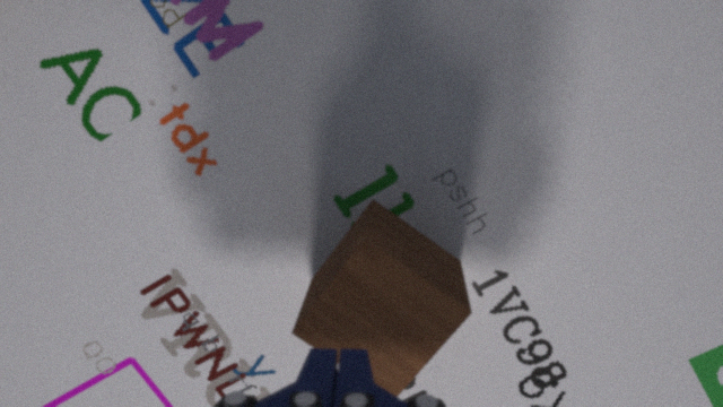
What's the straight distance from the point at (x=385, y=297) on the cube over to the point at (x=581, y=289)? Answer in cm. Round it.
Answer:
About 8 centimeters.
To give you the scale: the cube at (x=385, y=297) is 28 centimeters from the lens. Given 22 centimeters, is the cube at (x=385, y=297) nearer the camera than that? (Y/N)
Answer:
N.
